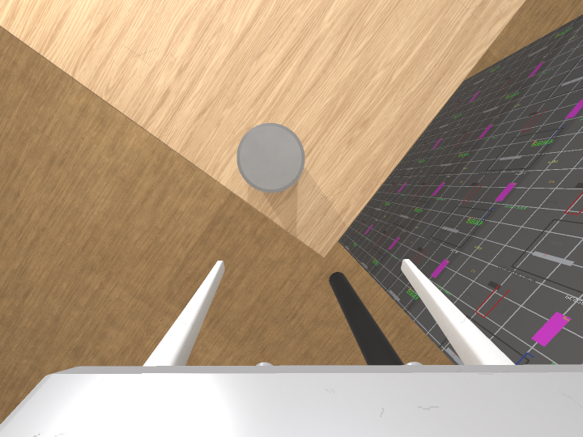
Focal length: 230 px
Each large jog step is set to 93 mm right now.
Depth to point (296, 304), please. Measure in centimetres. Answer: Close to 119.2 centimetres.
